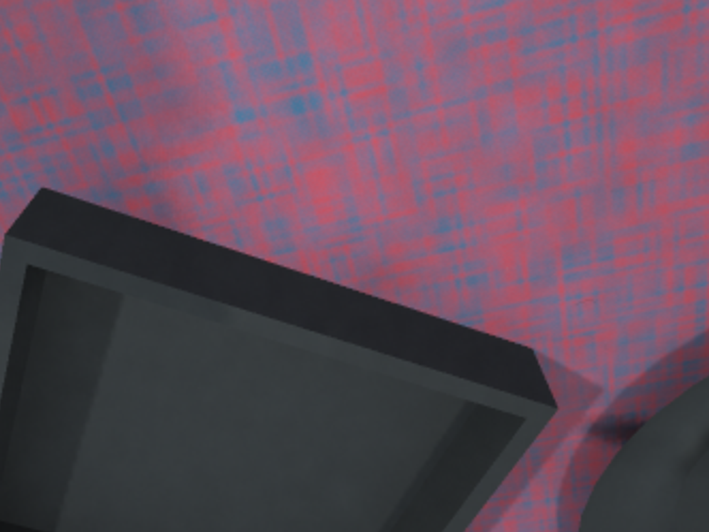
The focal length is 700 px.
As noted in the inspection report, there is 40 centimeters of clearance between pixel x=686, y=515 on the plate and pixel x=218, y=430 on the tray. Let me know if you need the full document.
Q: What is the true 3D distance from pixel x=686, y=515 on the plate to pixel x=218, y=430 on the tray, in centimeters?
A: 40
